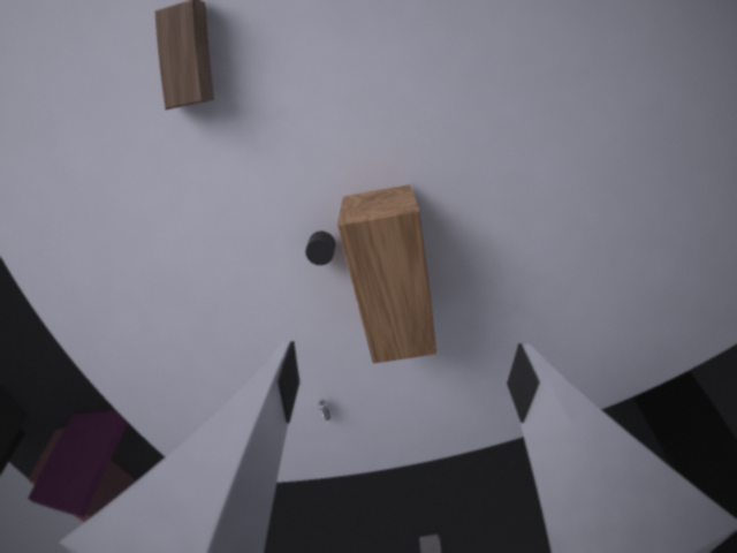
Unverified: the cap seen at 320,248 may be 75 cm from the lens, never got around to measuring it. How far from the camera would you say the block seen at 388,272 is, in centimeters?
18.4 cm
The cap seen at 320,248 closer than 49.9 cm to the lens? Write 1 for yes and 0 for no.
1
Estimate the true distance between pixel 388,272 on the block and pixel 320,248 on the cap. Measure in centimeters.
4.7 cm
